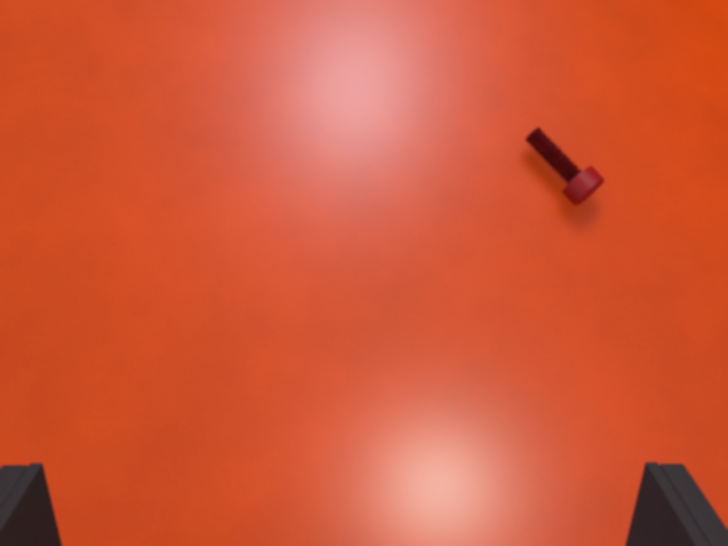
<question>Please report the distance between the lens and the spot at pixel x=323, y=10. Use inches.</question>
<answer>11.5 inches</answer>
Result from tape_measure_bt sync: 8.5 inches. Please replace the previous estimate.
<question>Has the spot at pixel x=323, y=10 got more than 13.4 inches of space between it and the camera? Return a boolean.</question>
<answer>false</answer>
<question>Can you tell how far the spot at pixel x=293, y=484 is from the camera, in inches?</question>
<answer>6.5 inches</answer>
